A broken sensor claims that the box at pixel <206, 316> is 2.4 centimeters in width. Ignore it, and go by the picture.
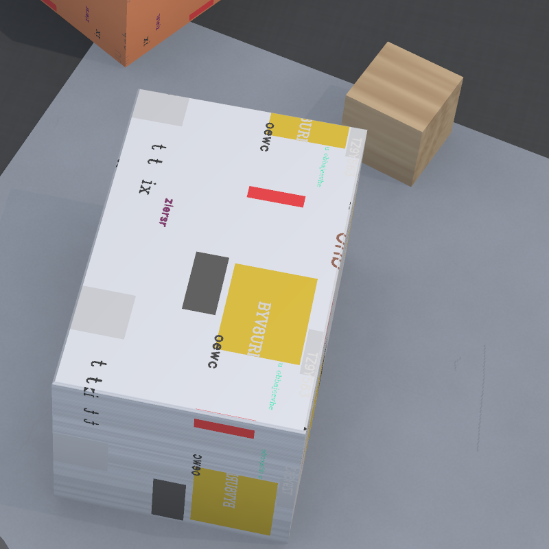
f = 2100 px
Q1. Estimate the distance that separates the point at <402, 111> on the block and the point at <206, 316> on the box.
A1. ~14.2 centimeters

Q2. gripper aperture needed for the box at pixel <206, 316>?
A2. ~7.8 centimeters

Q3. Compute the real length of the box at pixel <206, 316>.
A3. ~13.7 centimeters

